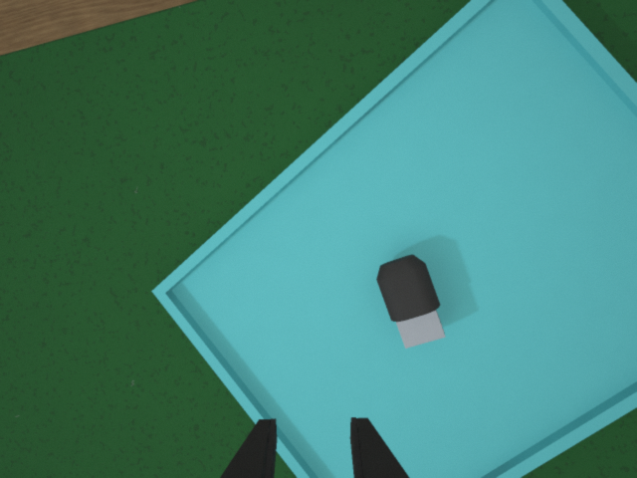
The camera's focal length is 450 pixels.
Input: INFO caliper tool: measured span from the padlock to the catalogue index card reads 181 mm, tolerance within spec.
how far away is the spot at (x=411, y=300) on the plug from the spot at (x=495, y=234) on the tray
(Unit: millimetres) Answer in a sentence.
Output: Between the spot at (x=495, y=234) on the tray and the spot at (x=411, y=300) on the plug, the distance is 55 mm.
